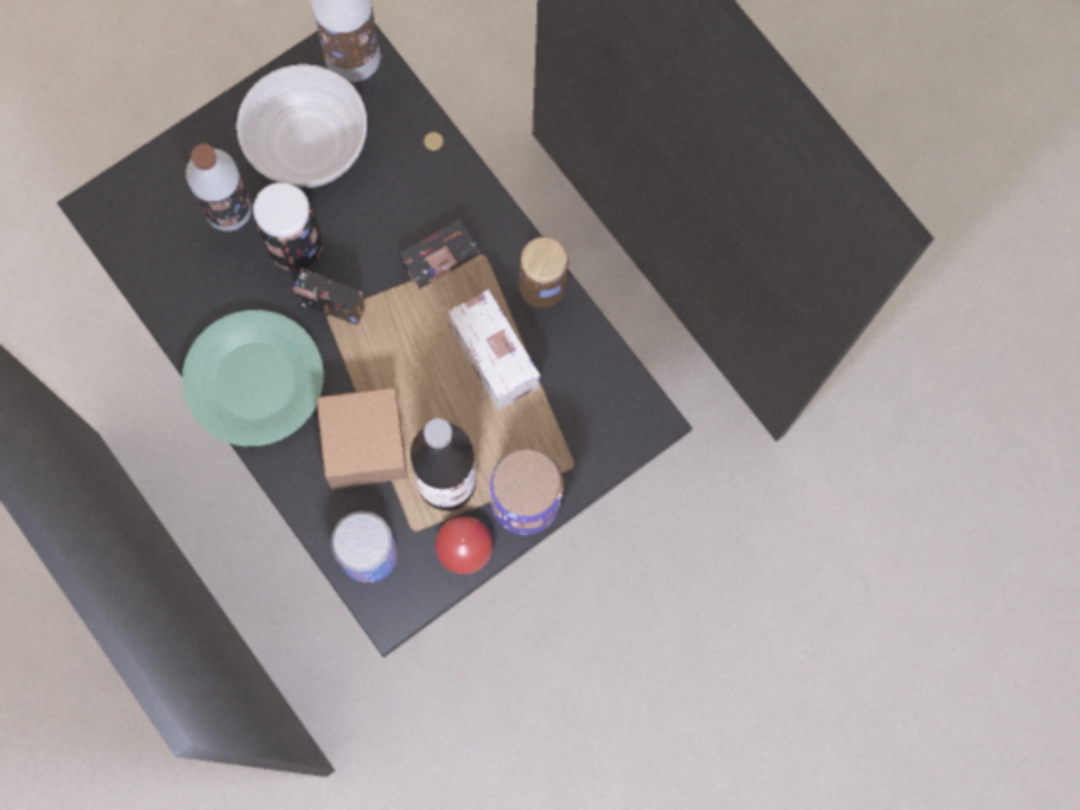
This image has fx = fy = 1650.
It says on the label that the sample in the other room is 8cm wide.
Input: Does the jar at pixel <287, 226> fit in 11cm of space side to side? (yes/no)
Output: Yes.
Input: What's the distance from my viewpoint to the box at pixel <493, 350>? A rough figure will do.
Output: 210cm.
